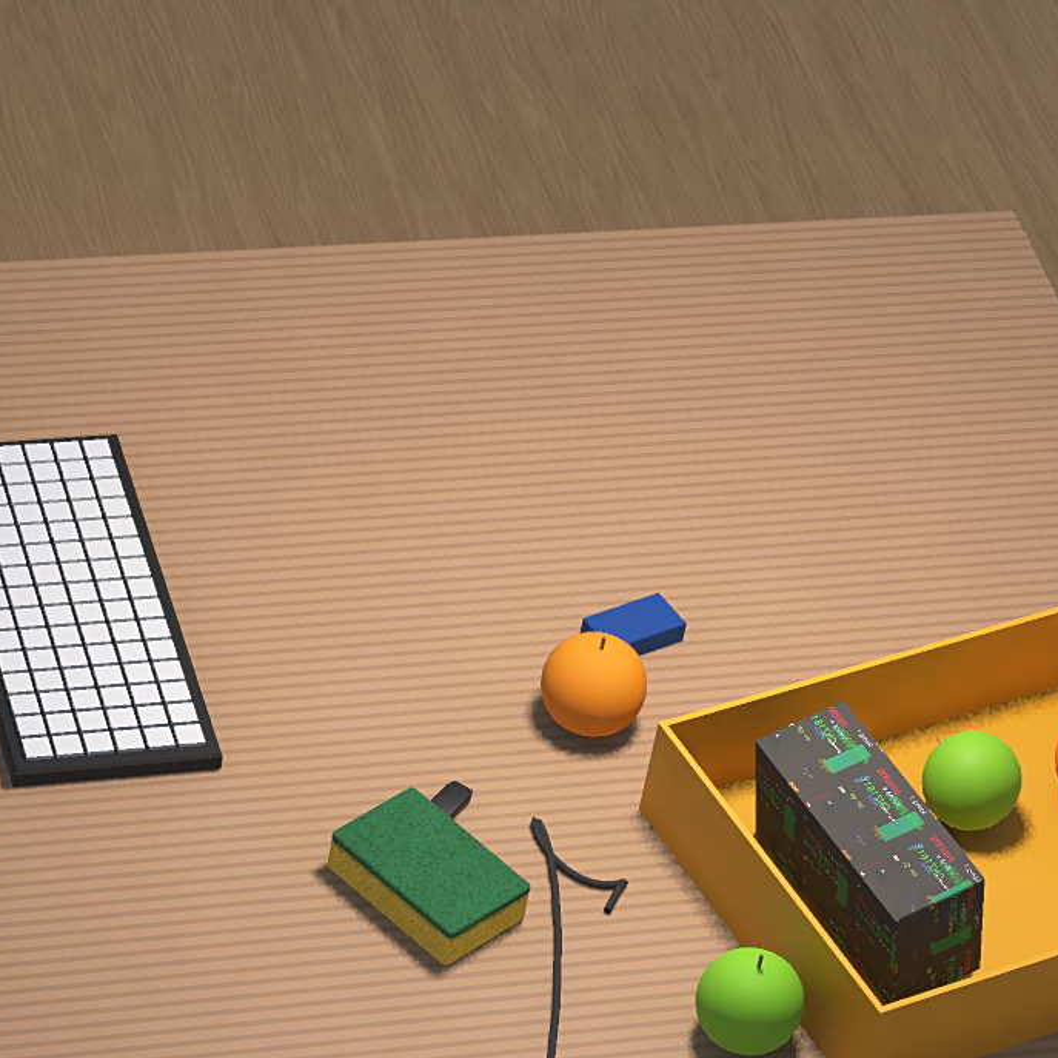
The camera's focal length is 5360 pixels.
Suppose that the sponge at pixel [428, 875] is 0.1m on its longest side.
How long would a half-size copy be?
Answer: 0.05m
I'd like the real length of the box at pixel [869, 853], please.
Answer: 0.17m
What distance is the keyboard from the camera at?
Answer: 2.99m
